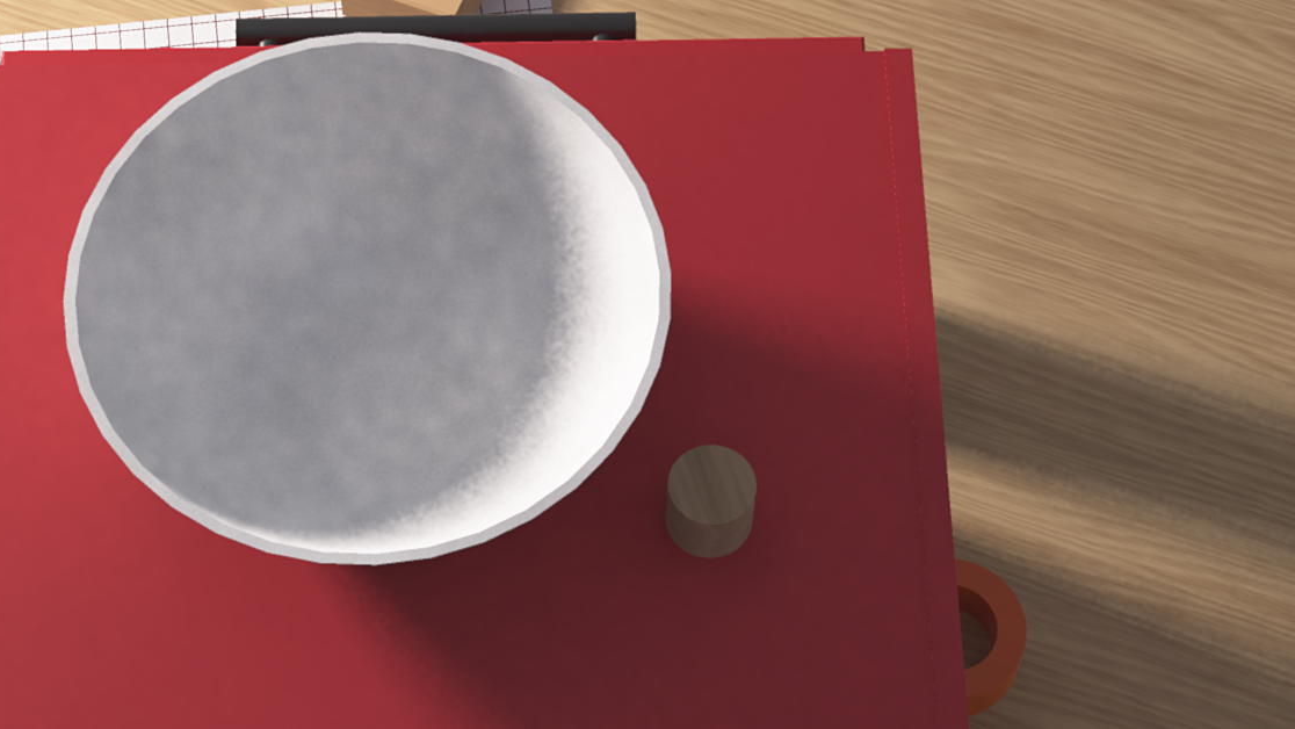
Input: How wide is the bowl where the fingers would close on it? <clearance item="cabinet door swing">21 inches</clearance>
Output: Around 6.1 inches.
